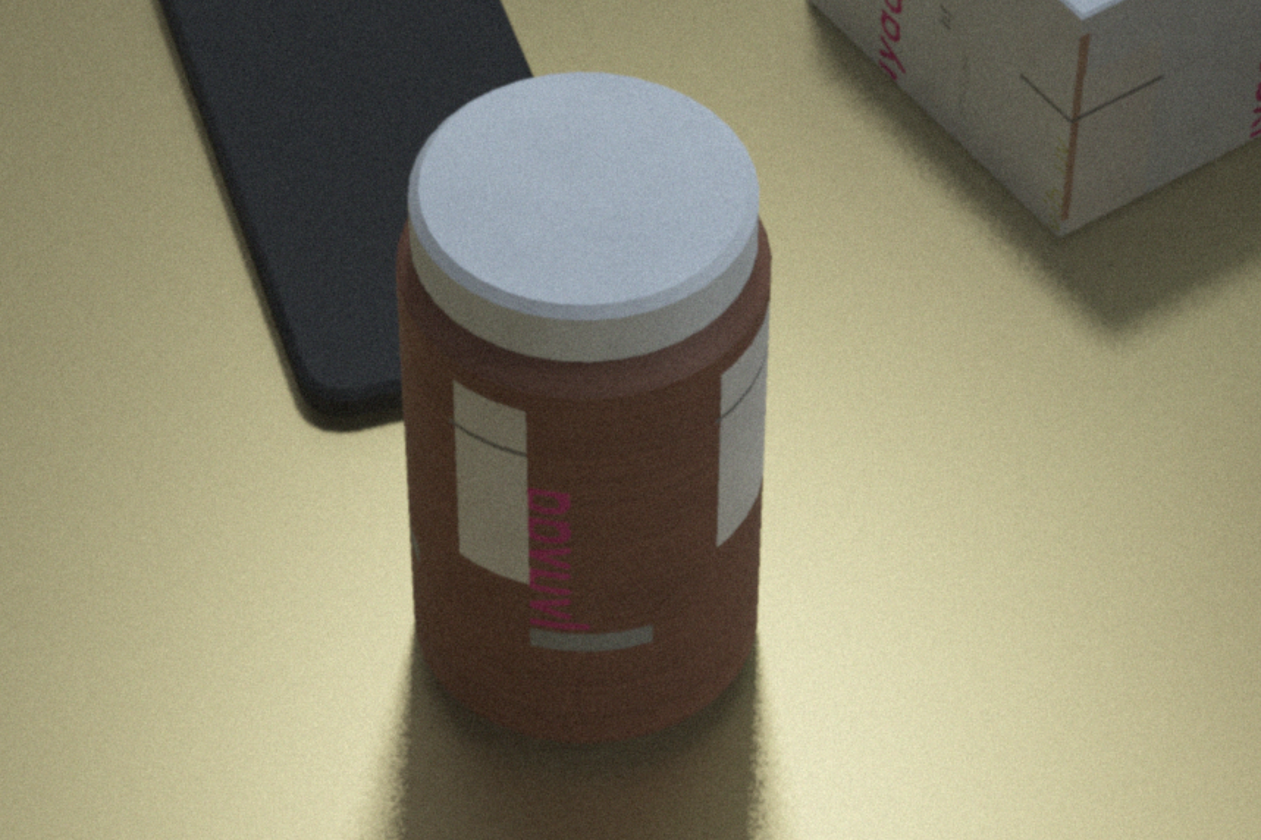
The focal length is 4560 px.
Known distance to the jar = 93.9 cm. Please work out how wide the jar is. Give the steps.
Distance = 93.9 cm (given)
Edges: (404, 407), (765, 407)
Span in the image = 765 − 404 = 361 px
Actual span = distance × span in the image / focal length = 93.9 × 361 / 4560 = 7.4 cm
